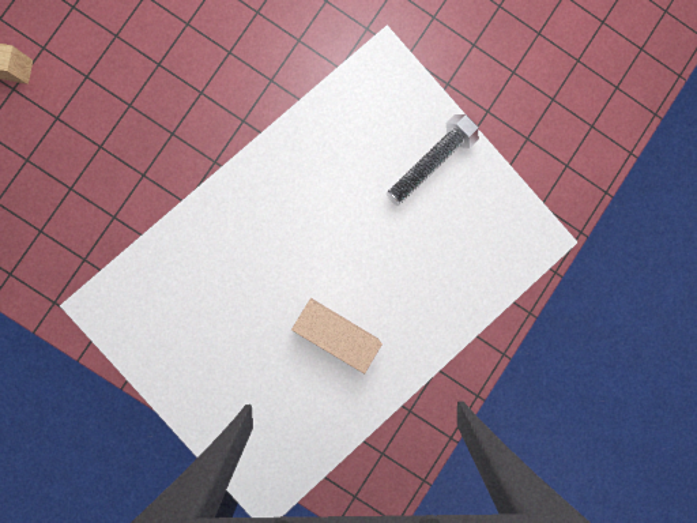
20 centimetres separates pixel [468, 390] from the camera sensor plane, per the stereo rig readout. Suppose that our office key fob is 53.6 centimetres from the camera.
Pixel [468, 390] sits 20 centimetres from the camera.
